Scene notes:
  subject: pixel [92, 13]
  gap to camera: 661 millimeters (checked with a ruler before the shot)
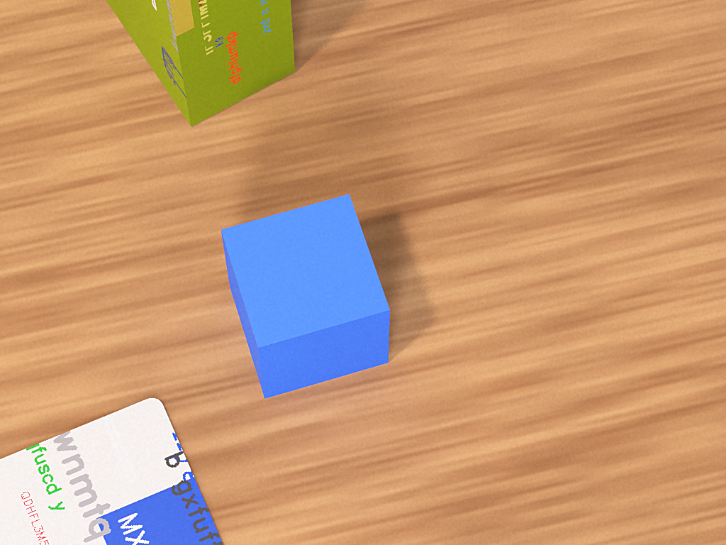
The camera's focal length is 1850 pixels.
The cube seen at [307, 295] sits 567 millimeters from the camera.
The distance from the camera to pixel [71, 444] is 590 millimeters.
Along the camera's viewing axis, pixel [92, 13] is 661 millimeters out.
